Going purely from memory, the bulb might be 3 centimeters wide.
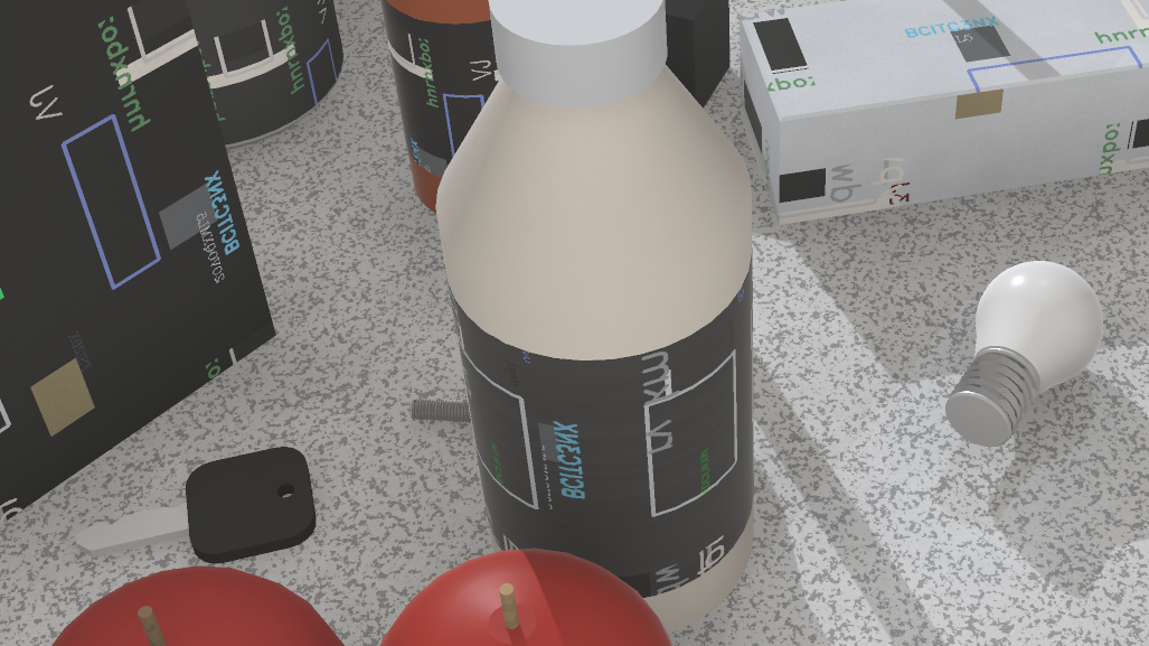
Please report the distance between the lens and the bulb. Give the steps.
True size ~ 2.5 cm
Edges: (977, 312), (1051, 386)
Size in the image = sqrt((1051 - 977)**2 + (386 - 312)**2) = 105 px
Focal length ~ 1760 px
Distance = focal length * true size / size in the image = 1760 * 2.5 / 105 = 41.9 cm
